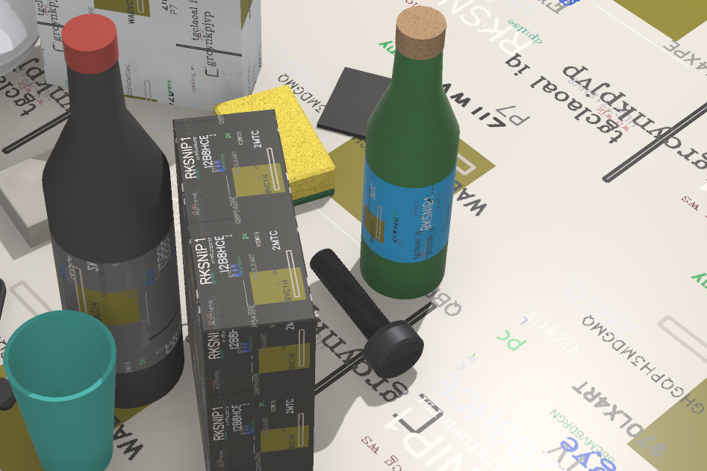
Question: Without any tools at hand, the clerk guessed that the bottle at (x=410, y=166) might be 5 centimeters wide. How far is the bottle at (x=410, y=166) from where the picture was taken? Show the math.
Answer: Physical size ≈ 5.9 cm
Edges: (365, 150), (457, 155)
Size in the image = √((457 - 365)² + (155 - 150)²) = 92 px
Focal length ≈ 1680 px
Distance = focal length · physical size / size in the image = 1680 · 5.9 / 92 = 107.7 cm
